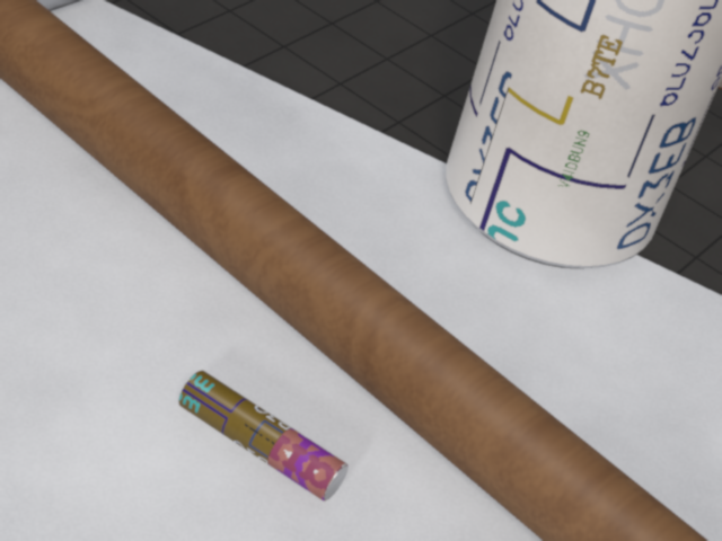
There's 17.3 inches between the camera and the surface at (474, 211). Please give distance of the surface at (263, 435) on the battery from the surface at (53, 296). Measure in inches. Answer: 2.8 inches.
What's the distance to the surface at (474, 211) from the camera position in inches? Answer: 17.3 inches.
